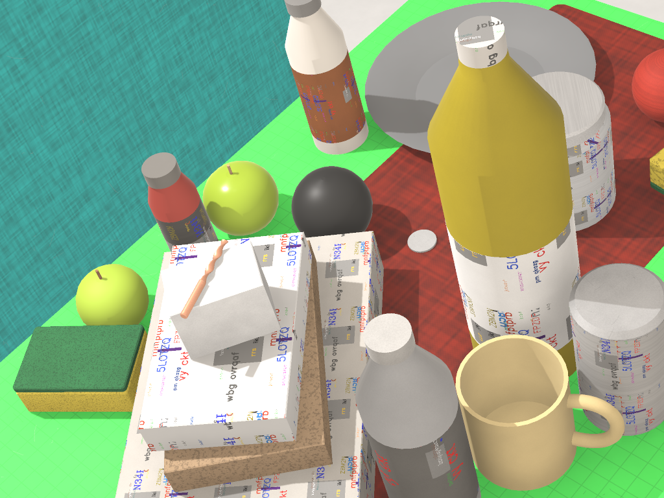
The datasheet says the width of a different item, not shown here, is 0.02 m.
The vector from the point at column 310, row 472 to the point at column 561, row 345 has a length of 0.21 m.
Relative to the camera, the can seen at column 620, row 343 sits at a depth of 0.81 m.
